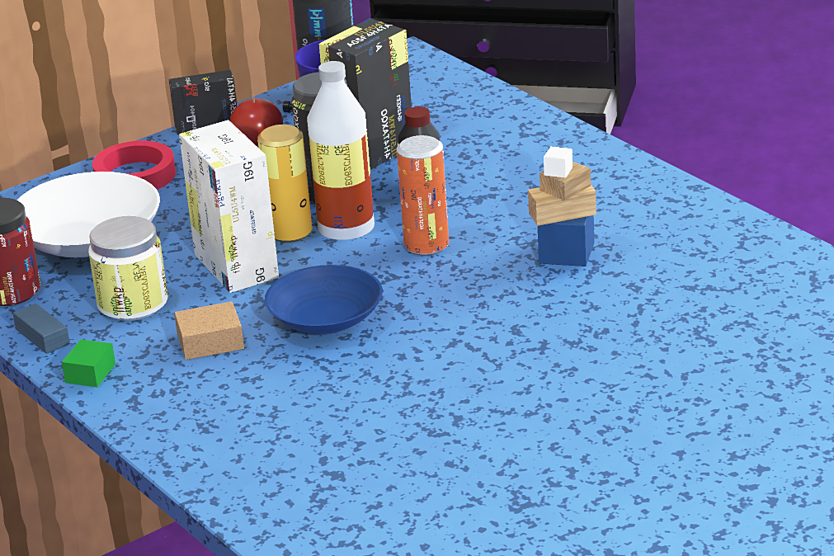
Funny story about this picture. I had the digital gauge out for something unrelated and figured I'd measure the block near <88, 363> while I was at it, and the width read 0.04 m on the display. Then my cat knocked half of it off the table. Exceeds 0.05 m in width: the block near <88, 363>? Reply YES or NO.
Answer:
NO
